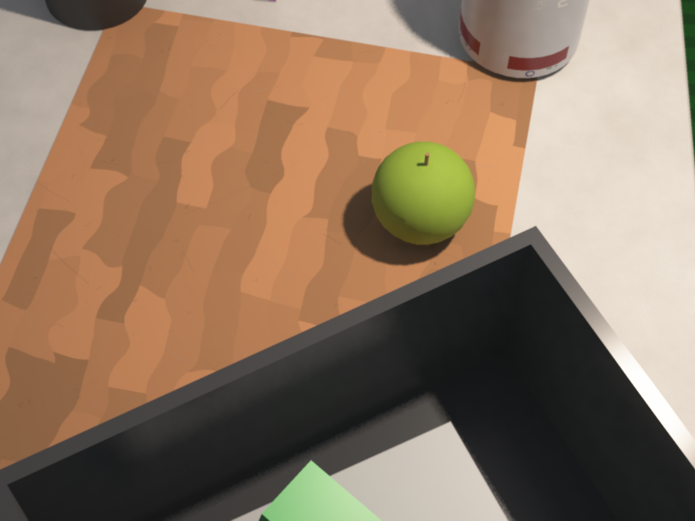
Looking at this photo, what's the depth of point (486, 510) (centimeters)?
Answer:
63
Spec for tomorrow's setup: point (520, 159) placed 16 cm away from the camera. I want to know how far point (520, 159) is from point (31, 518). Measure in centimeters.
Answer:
39.5
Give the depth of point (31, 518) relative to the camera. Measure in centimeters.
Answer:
58.2
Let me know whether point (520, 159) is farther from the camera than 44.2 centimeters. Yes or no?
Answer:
yes
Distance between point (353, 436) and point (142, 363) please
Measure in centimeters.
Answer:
13.4
